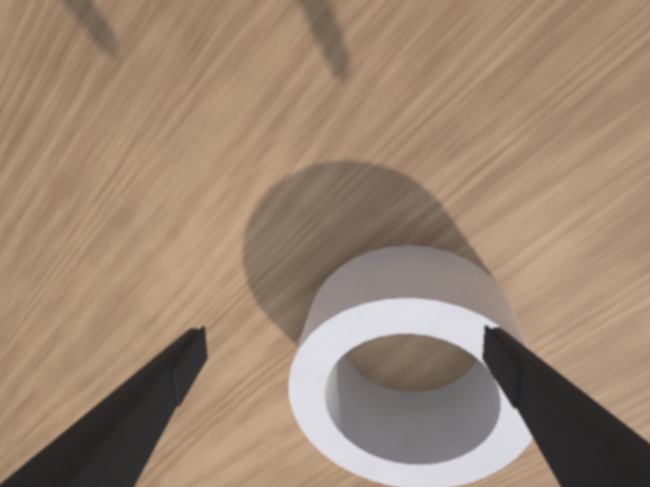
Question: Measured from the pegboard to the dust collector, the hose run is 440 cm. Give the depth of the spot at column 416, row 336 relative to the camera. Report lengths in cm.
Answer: 23.9 cm

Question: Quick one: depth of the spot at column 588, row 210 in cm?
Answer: 19.7 cm

